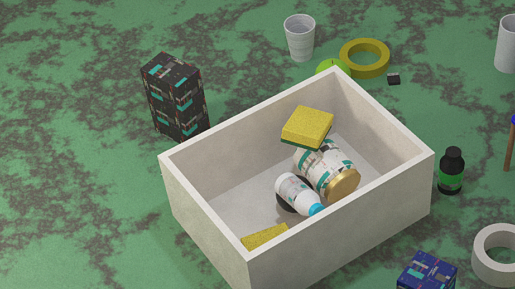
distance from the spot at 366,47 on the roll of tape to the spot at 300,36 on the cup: 0.17 meters
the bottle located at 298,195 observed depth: 1.59 meters
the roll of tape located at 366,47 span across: 0.11 meters
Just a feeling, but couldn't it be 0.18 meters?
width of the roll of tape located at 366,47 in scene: 0.11 meters
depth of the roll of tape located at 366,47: 2.01 meters
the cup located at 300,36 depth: 1.93 meters
